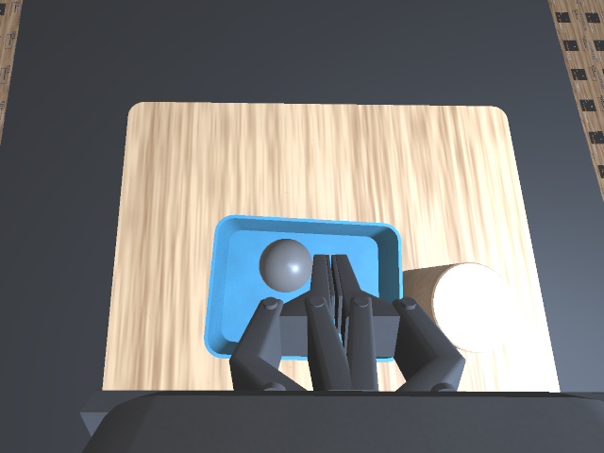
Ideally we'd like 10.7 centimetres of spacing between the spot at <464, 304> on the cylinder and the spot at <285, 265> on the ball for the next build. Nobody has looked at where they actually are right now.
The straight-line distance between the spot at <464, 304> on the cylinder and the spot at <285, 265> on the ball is 11.8 centimetres.
